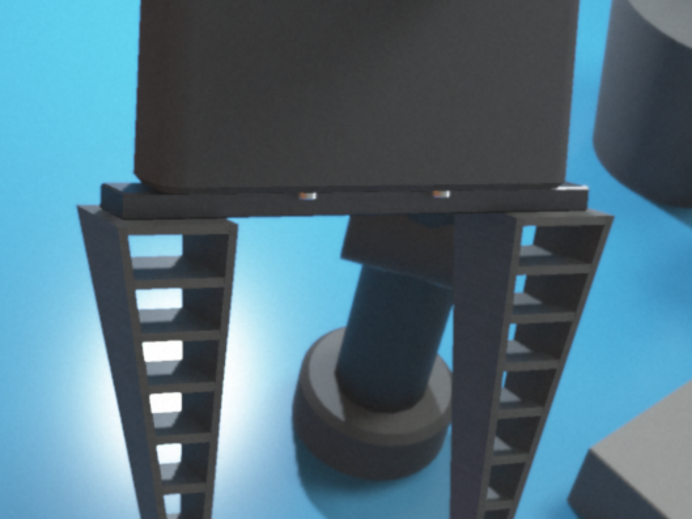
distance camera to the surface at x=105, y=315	37.4 cm.
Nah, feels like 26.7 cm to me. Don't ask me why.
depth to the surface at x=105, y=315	37.4 cm.
